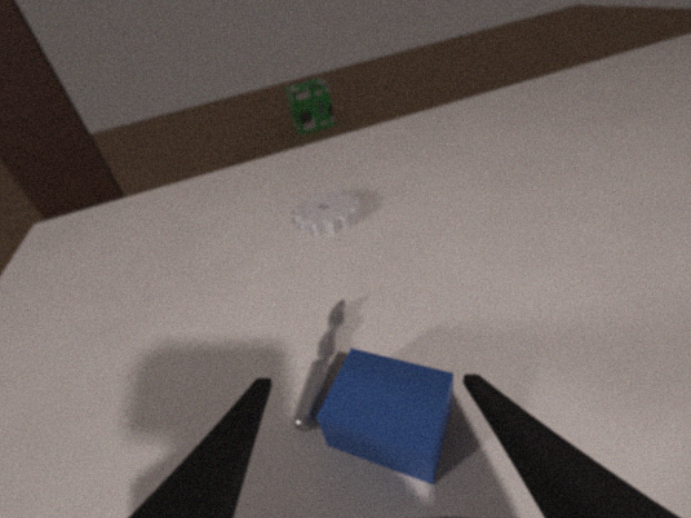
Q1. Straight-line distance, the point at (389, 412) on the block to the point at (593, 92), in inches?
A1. 18.1 inches

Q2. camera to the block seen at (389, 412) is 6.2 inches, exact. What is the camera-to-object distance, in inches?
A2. 6.2 inches

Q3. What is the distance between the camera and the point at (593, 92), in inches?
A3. 18 inches

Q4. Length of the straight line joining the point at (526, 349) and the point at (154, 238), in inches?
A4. 12.3 inches

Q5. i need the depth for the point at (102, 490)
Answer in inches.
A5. 6.8 inches

